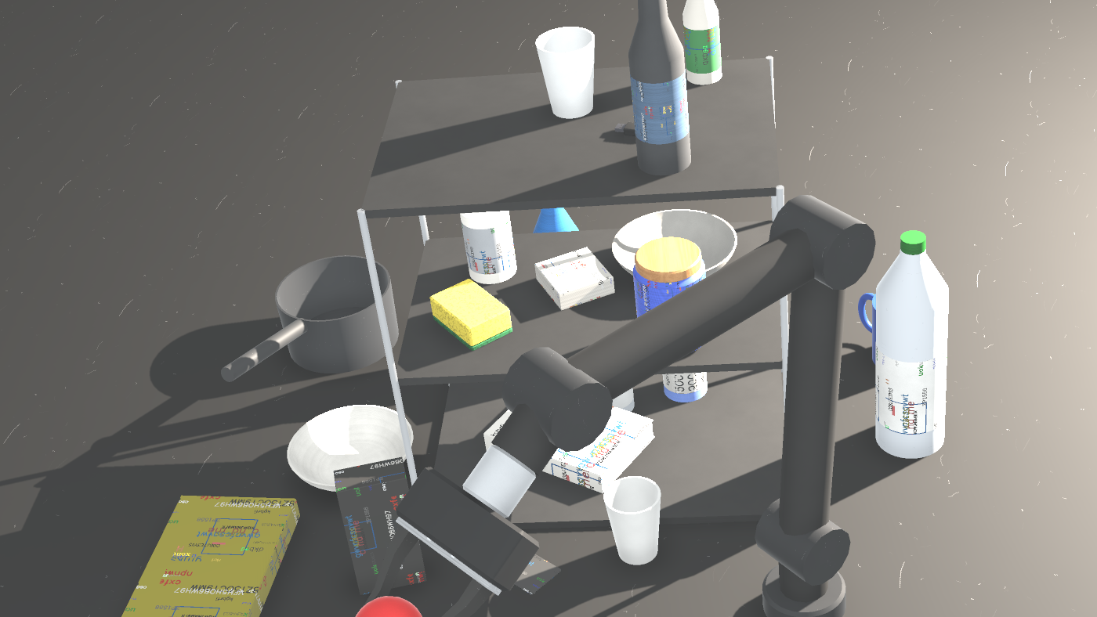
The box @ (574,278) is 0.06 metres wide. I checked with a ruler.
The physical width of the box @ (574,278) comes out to 0.06 metres.
